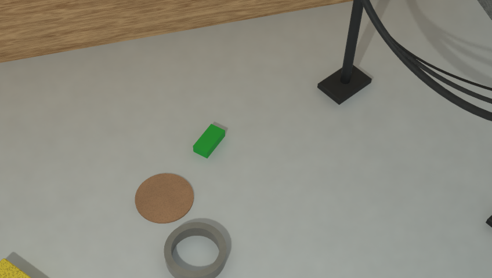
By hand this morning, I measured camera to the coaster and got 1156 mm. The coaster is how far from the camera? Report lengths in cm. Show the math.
Distance = 115.6 cm (your figure)
Answer: 115.6 cm
